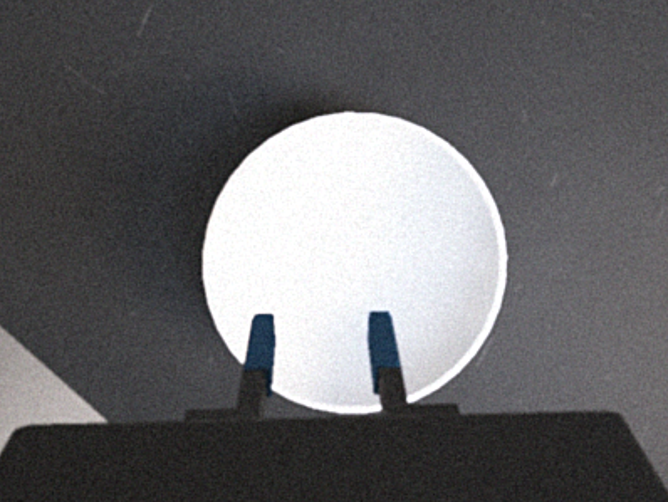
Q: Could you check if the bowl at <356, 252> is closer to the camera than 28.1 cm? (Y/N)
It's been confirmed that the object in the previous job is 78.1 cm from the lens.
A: N
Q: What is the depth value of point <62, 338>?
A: The camera is separated from point <62, 338> by 34.8 cm.
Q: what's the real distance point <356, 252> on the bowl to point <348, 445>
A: Between point <356, 252> on the bowl and point <348, 445>, the distance is 25.5 cm.
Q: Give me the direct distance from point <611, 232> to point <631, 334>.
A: As the crow flies, point <611, 232> to point <631, 334> is 7.6 cm.
